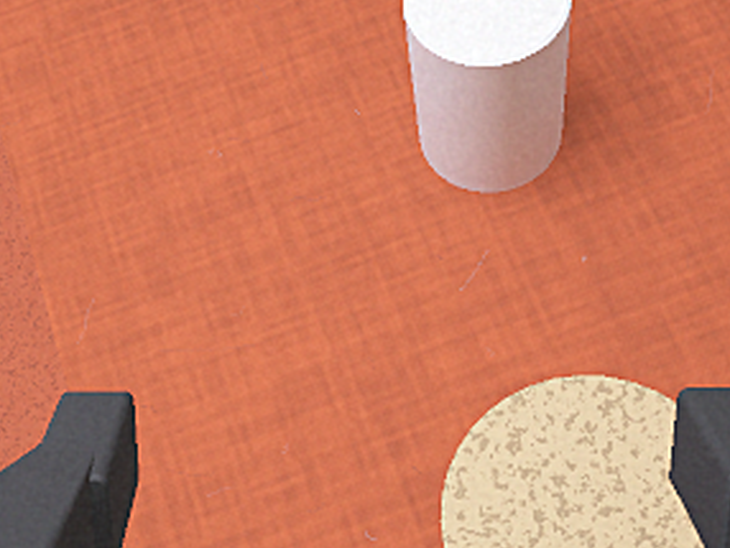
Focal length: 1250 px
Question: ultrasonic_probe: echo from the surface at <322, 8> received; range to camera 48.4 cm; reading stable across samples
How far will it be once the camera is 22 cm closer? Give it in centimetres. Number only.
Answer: 26.4

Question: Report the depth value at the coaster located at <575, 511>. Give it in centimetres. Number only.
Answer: 38.9

